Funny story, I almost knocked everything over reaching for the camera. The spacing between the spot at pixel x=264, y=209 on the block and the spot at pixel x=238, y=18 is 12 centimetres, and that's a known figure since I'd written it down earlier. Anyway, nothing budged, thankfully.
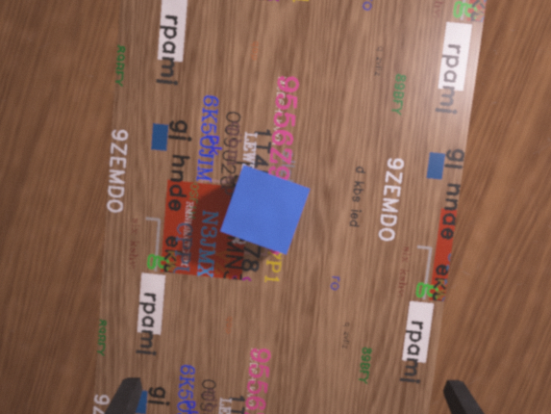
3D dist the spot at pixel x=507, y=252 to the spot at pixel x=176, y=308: 21 centimetres
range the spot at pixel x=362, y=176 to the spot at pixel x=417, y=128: 4 centimetres
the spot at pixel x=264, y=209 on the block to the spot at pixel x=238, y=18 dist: 12 centimetres
